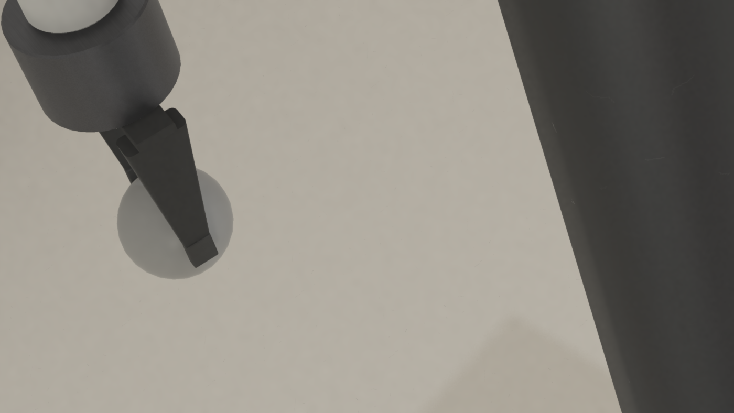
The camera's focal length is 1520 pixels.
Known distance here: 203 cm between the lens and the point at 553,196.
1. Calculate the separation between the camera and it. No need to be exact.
203 cm
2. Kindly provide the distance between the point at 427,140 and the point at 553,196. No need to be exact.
21 cm
